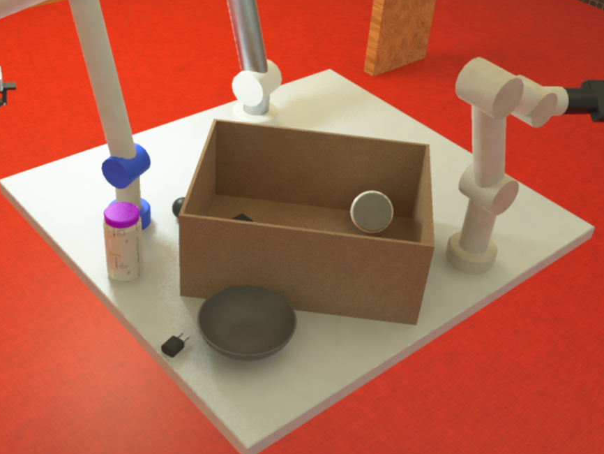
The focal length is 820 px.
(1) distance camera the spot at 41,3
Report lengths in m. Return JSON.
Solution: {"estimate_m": 4}
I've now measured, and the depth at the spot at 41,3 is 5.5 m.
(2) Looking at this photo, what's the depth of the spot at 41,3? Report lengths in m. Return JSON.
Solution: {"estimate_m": 5.5}
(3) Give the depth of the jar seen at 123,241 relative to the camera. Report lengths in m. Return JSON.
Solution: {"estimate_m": 1.8}
